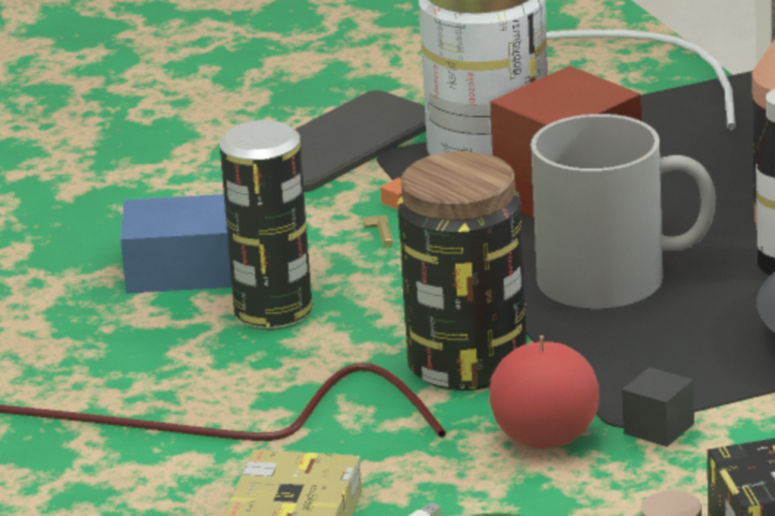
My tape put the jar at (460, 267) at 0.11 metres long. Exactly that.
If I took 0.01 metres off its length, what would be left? 0.1 metres
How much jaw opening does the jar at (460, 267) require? approximately 0.06 metres
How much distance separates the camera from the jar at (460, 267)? approximately 1.74 metres
